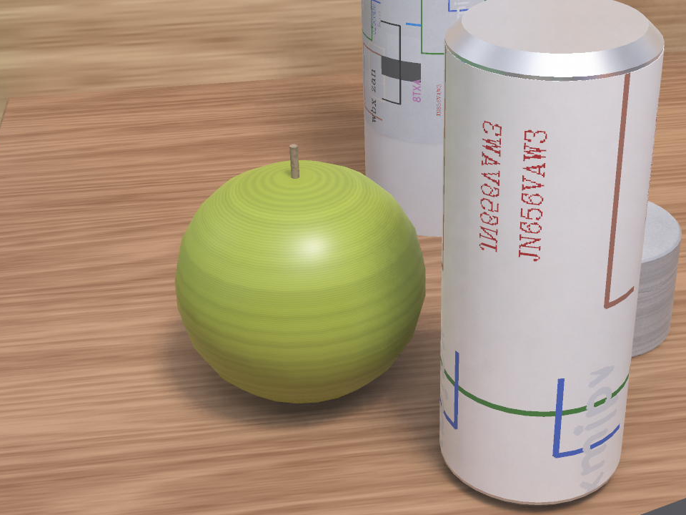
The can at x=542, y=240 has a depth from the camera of 29.4 cm.
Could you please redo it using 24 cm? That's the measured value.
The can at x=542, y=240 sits 24 cm from the camera.
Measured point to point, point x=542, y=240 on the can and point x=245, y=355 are 8.3 cm apart.
